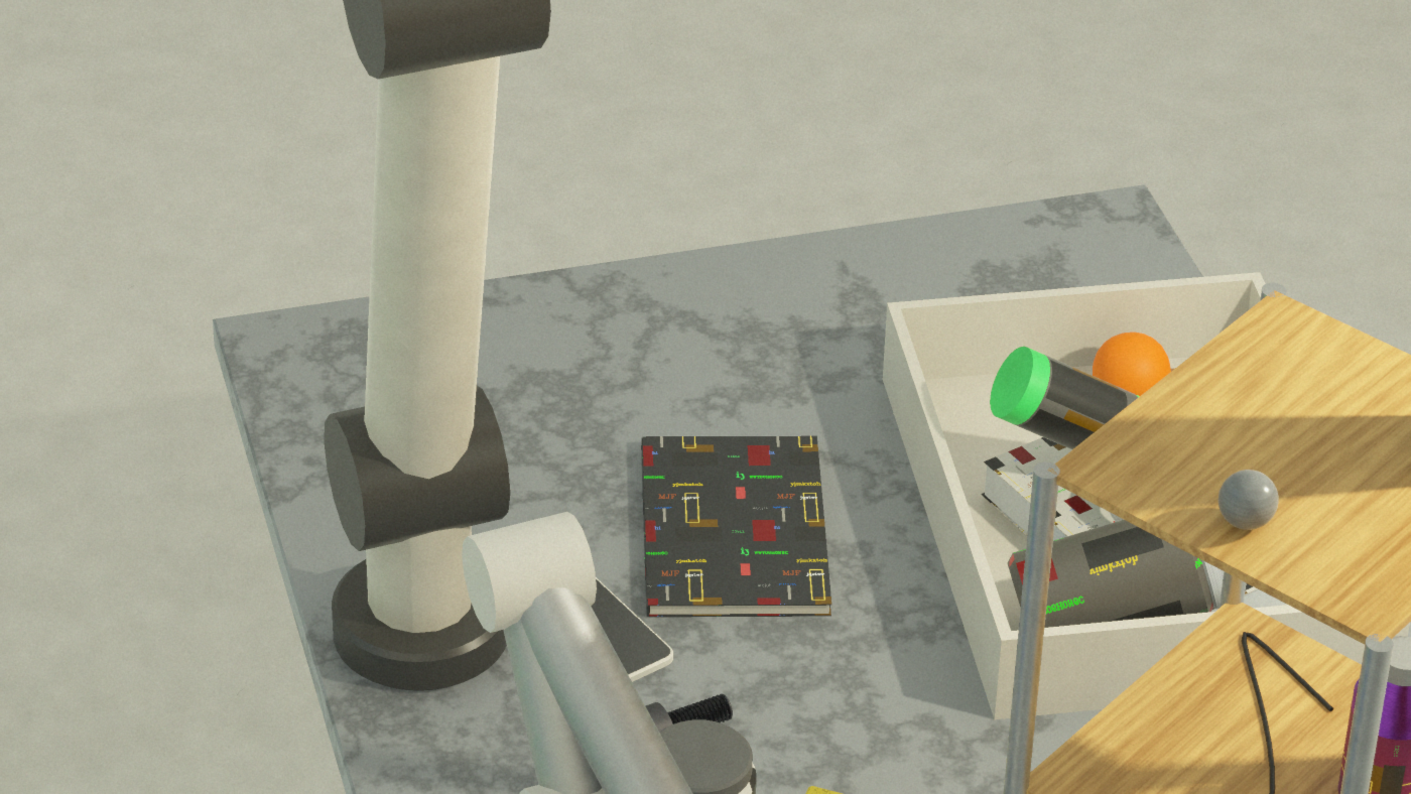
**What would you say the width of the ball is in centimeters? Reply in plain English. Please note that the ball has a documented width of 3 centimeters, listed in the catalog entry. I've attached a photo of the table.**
3 centimeters wide.

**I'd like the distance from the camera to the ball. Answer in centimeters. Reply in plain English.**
That's 200 centimeters.

